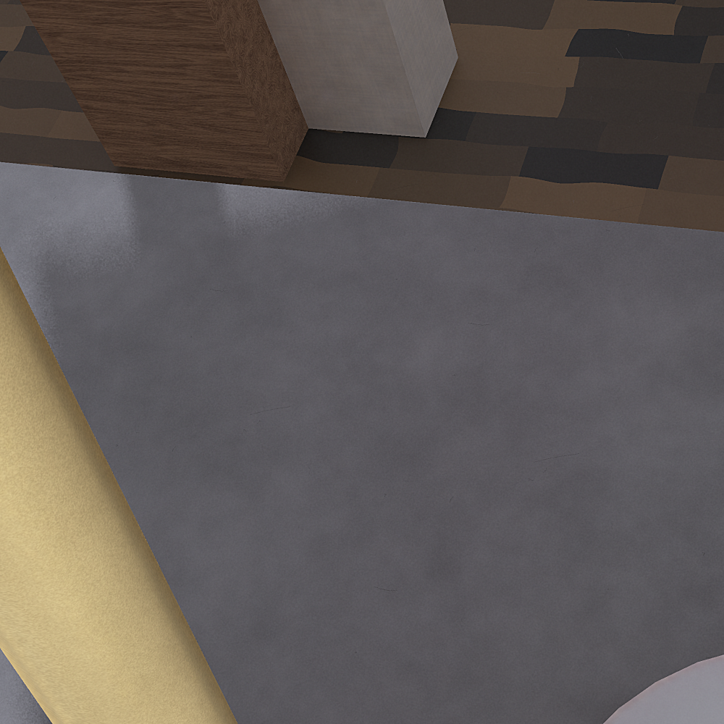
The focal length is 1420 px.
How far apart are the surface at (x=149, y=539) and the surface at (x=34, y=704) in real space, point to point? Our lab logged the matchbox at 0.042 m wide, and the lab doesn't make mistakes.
0.095 m
